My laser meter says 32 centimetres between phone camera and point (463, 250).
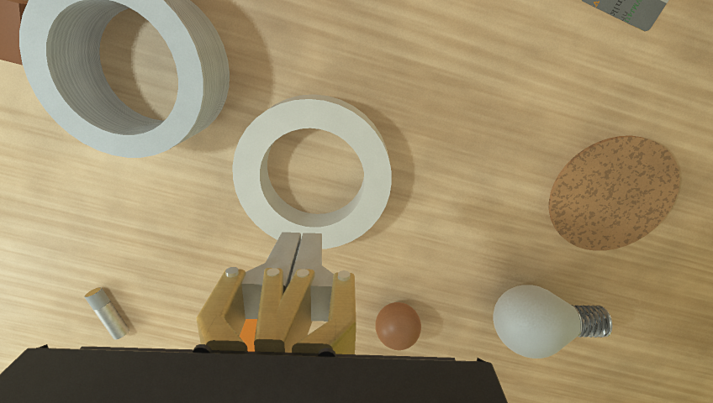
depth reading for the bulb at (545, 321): 28.4 centimetres
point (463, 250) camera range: 32 centimetres
